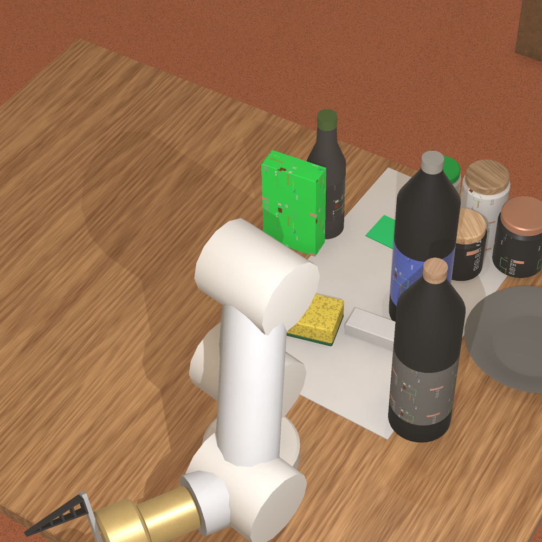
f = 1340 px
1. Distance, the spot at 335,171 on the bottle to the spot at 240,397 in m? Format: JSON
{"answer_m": 0.55}
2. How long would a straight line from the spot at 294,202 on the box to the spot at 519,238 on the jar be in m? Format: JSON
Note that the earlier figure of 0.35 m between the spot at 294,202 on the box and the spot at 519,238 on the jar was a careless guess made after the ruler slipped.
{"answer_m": 0.34}
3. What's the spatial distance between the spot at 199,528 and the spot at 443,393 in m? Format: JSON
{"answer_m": 0.38}
